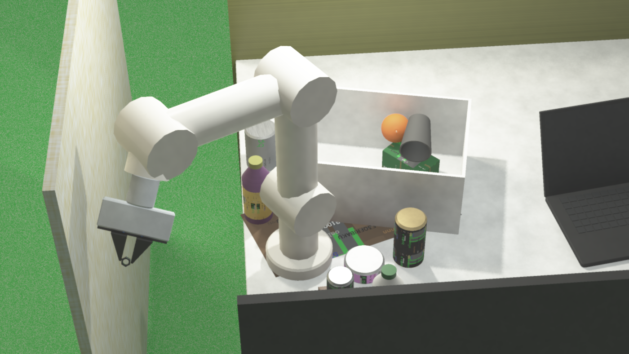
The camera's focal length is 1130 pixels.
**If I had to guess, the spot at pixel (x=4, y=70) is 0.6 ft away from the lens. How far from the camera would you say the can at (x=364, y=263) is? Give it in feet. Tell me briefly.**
7.7 ft.

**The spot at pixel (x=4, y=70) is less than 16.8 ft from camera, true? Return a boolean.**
true

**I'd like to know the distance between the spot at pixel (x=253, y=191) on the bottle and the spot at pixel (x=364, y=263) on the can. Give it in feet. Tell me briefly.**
Around 0.9 ft, point to point.

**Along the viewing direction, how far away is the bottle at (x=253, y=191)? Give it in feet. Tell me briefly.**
Looks like 8 ft.

